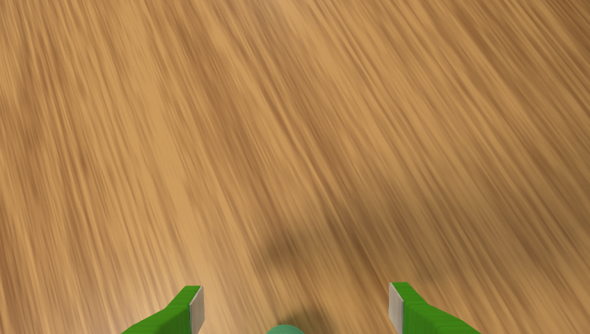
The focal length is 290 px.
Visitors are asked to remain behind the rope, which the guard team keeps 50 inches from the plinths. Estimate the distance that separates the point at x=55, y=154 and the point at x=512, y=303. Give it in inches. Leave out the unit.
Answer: 14.3
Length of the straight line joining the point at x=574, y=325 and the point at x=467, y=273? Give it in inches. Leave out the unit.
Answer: 2.5
